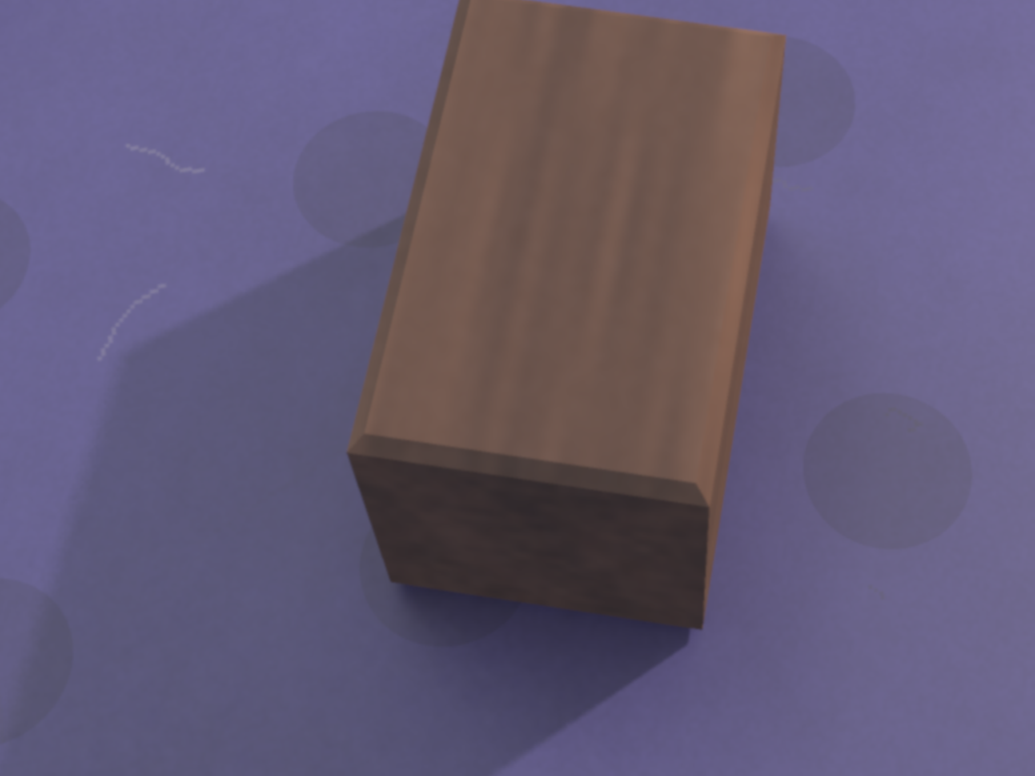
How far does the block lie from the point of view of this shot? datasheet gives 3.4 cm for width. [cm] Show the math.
Physical size ≈ 3.4 cm (your figure)
Edge pixels: (390, 277), (748, 334)
Size in the image = sqrt((748 - 390)^2 + (334 - 277)^2) = 363 px
Focal length ≈ 2100 px
Depth = focal length * physical size / size in the image = 2100 * 3.4 / 363 = 19.7 cm
